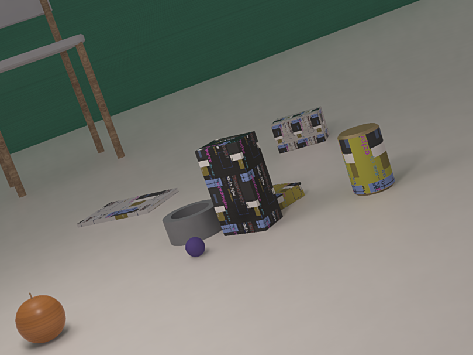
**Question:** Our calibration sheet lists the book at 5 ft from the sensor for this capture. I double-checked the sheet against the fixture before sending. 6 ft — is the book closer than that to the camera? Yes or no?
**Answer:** Yes

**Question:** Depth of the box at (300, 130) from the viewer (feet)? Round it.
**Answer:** 5 ft

